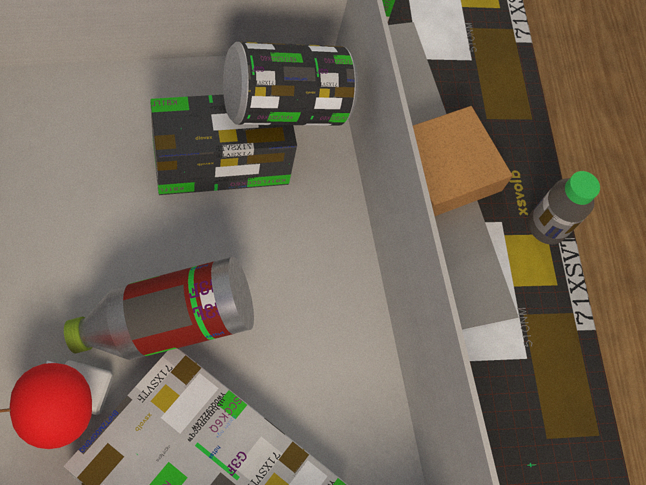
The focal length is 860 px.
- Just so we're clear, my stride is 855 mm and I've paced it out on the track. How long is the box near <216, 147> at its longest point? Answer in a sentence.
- It's about 132 mm long.
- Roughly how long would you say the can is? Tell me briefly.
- Roughly 124 mm at its longest.
